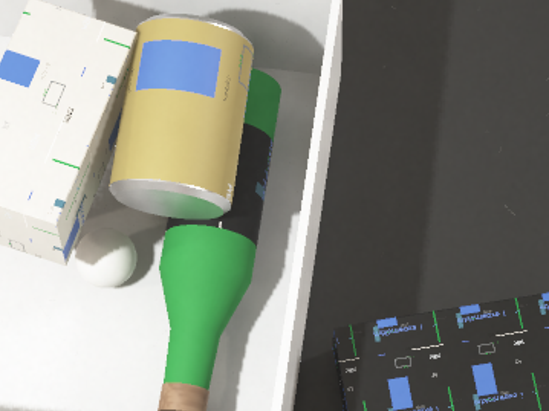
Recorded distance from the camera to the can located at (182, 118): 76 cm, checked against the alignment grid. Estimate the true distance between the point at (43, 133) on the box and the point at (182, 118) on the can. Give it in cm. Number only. 8
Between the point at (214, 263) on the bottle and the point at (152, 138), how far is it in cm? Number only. 9.6
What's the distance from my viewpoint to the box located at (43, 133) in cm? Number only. 75.7
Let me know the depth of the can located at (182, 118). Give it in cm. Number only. 76
